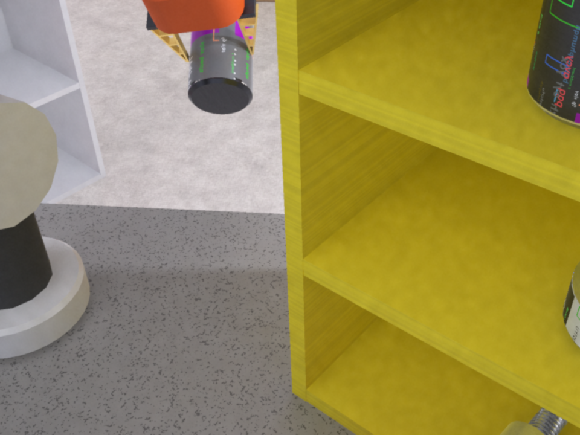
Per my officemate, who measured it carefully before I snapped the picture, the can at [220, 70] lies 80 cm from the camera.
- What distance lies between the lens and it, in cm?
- 80 cm
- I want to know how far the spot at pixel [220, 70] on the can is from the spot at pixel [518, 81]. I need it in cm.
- 47.5 cm
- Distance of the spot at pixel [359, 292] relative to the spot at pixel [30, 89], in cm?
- 148.7 cm
